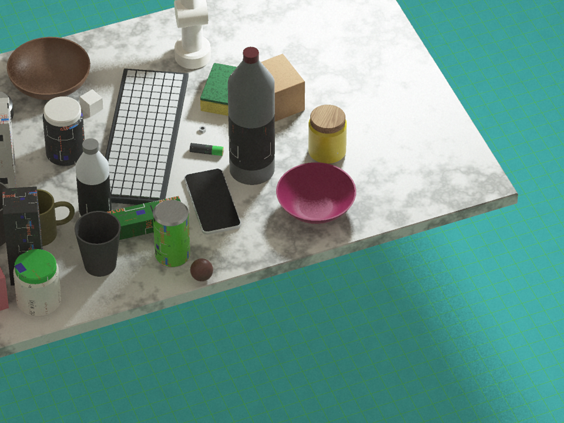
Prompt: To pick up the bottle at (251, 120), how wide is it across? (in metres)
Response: Approx. 0.09 m.

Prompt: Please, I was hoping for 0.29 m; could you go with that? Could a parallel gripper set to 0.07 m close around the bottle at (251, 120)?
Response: No.

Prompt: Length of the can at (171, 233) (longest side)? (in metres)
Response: Approx. 0.13 m.

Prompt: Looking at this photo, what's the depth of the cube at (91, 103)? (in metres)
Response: Approx. 5.25 m.

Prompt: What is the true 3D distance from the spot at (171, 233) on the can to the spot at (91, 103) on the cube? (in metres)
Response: Approx. 0.45 m.

